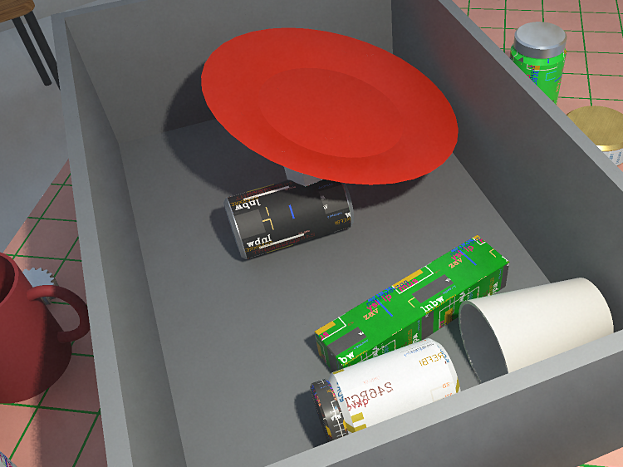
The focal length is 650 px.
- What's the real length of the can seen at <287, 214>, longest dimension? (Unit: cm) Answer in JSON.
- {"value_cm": 12.1}
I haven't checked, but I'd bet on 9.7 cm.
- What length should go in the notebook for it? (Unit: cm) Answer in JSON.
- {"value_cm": 12.1}
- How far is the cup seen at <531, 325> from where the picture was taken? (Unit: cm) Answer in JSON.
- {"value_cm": 51.4}
